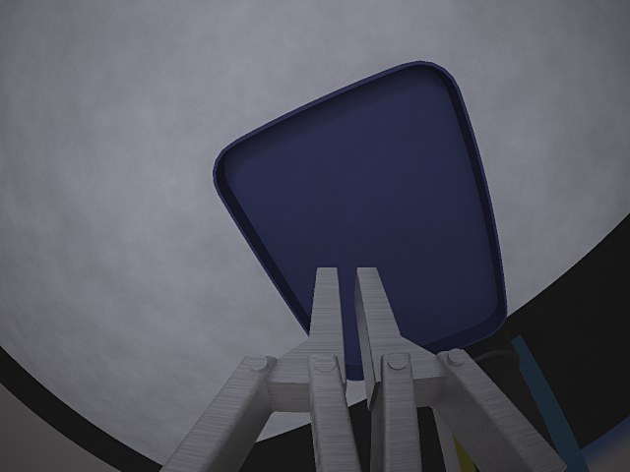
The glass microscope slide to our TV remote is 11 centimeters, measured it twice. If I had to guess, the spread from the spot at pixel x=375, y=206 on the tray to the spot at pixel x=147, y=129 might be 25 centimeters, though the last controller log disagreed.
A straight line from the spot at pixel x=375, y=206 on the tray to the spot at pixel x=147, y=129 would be 18.4 centimeters long.
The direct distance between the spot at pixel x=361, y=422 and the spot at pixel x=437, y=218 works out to 183.2 centimeters.
